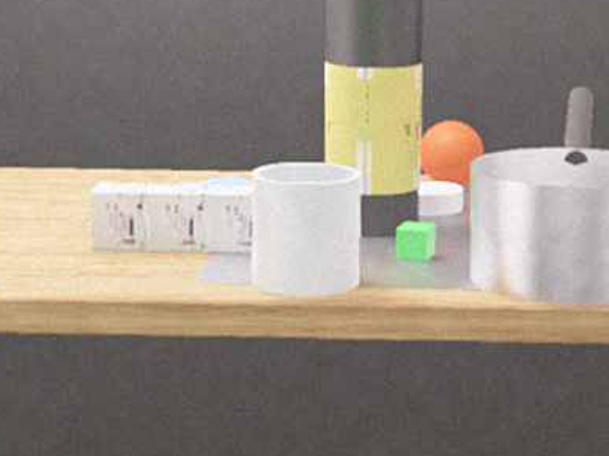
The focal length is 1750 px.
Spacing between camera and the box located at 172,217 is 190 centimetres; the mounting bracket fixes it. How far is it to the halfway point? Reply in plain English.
It works out to 95 centimetres.
